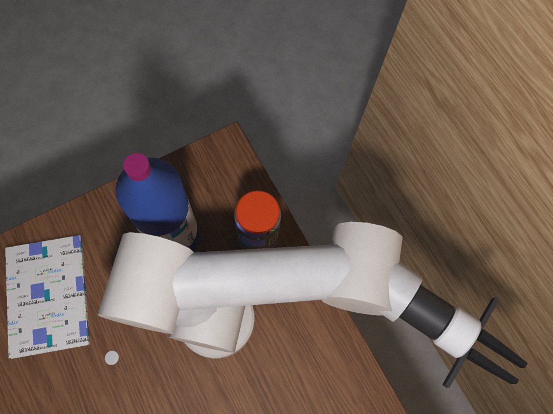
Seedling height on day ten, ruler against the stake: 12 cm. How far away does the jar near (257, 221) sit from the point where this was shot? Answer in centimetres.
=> 78.4 cm.
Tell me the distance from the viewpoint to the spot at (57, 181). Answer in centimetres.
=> 180.3 cm.
